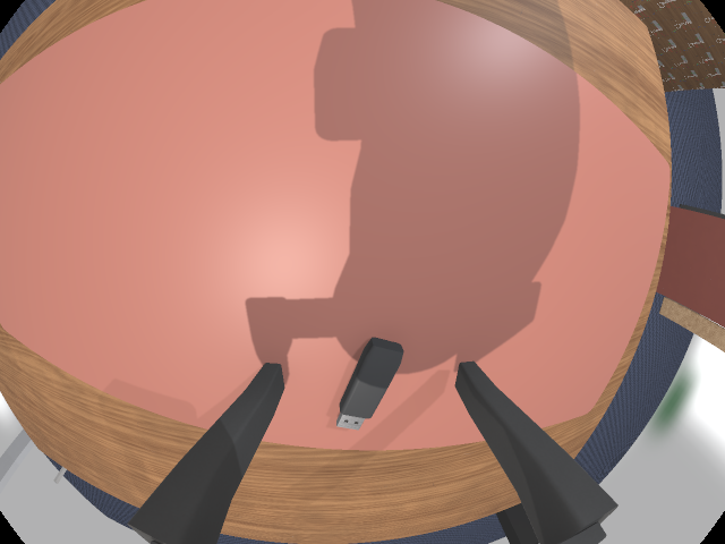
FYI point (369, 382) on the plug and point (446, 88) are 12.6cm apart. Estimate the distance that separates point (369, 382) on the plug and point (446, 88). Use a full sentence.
As the crow flies, point (369, 382) on the plug to point (446, 88) is 12.6cm.
